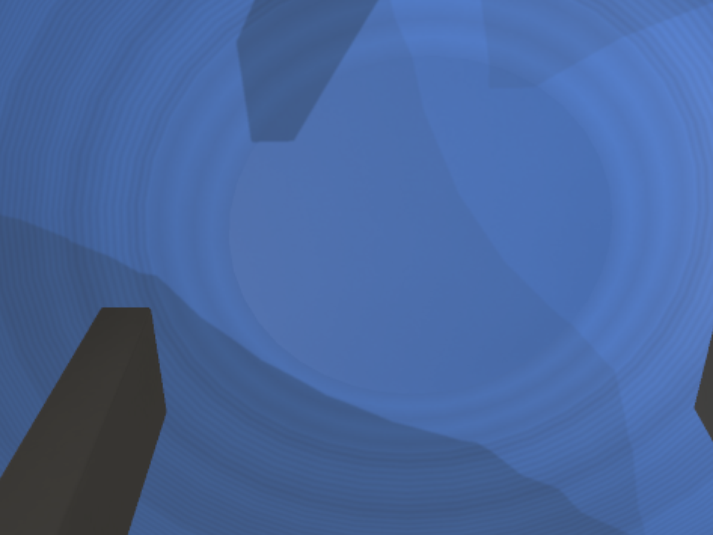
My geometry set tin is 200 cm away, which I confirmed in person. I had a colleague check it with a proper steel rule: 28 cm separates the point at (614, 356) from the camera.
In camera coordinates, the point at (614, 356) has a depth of 28 cm.
